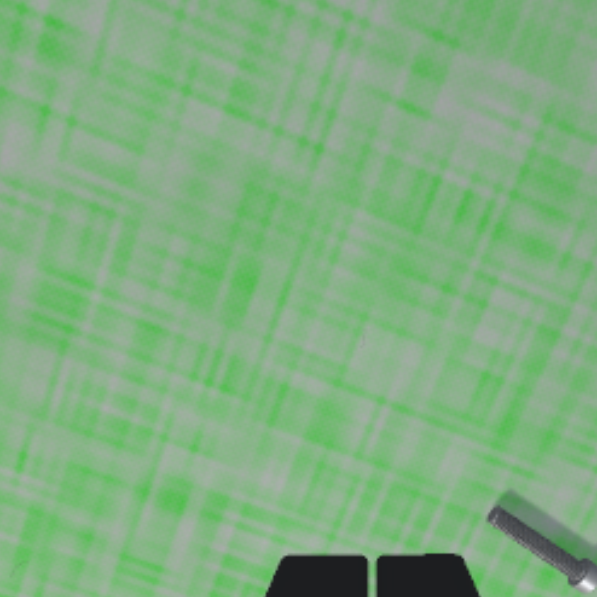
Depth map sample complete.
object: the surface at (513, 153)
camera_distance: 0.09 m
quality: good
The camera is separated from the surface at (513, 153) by 0.09 m.
